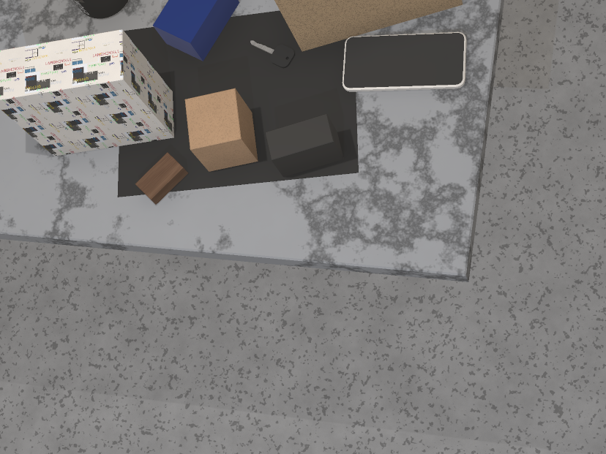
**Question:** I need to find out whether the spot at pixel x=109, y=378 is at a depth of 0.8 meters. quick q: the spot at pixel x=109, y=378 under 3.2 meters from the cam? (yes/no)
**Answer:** yes

